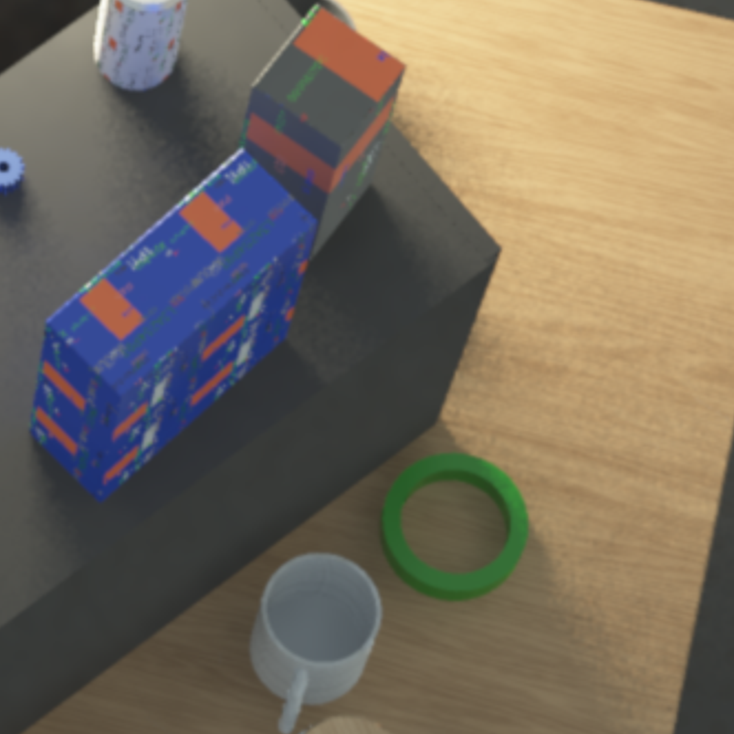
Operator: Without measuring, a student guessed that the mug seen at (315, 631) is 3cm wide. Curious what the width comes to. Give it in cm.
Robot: approximately 8cm
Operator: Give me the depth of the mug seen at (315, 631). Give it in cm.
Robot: approximately 365cm
